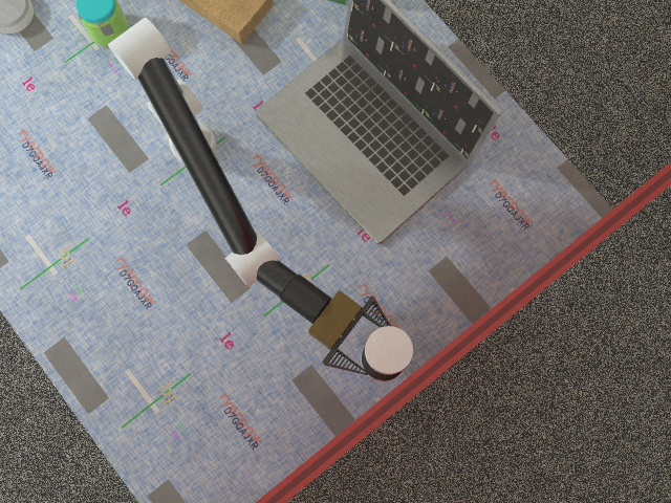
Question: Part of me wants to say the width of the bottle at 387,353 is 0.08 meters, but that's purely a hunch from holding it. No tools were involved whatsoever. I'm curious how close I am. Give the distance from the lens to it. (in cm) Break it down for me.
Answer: Actual size ~ 6.4 cm
Opposite edges: (366, 344), (406, 364)
Size in pixels = sqrt((406 - 366)**2 + (364 - 344)**2) = 45 px
Focal length ~ 830 px
Distance from the camera = focal length * actual size / size in pixels = 830 * 6.4 / 45 = 118.0 cm
